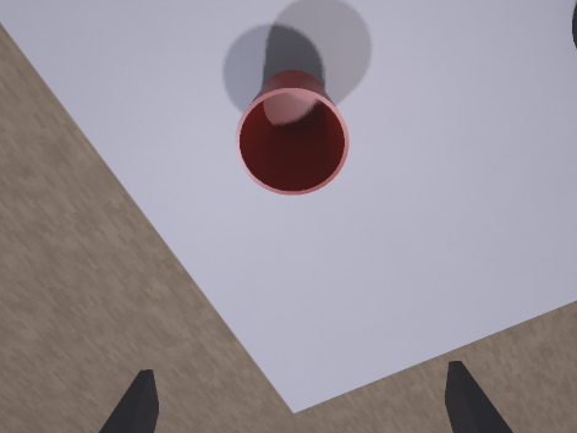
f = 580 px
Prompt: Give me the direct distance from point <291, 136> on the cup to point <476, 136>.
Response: Around 15.7 cm.

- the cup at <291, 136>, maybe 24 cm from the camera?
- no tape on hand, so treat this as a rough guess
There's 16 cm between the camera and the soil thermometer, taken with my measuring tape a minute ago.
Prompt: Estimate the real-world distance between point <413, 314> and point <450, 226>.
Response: Around 10.3 cm.

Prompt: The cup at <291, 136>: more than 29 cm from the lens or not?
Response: Yes.

